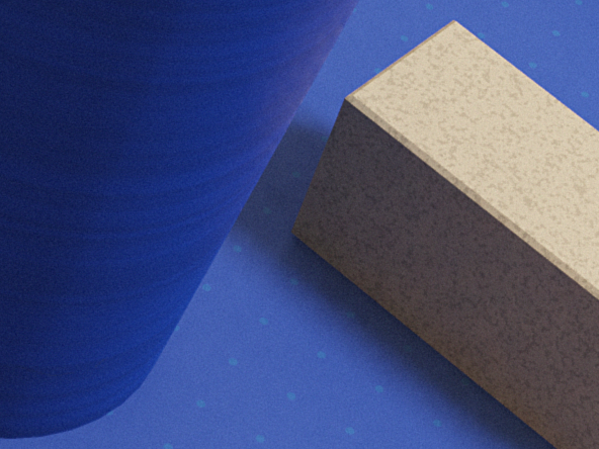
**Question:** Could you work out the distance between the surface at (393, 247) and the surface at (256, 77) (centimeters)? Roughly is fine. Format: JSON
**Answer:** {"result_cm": 9}

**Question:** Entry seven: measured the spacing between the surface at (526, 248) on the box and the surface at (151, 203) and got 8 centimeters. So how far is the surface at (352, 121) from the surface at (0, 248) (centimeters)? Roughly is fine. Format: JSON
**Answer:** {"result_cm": 8}

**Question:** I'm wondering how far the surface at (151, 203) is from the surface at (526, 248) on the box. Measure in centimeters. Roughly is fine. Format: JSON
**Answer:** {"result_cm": 8}

